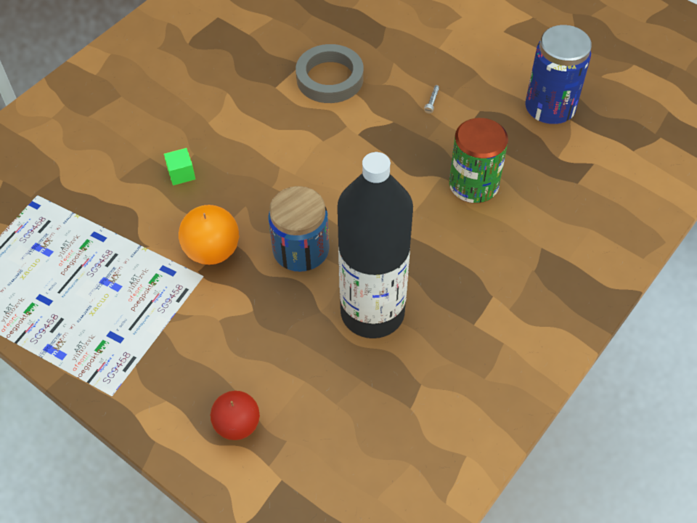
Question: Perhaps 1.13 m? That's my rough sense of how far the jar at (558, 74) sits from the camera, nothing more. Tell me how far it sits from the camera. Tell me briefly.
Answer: The distance from the camera to the jar at (558, 74) is 1.37 m.

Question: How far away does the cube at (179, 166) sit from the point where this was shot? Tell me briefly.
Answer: The cube at (179, 166) is at a depth of 1.38 m.

